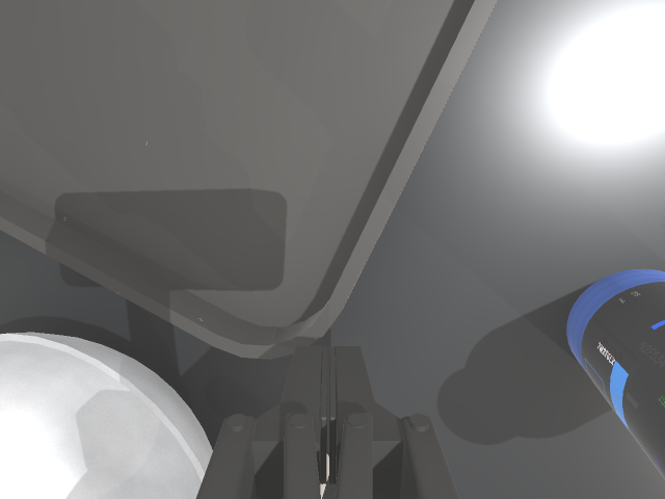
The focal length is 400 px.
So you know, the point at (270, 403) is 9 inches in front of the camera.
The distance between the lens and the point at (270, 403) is 9 inches.
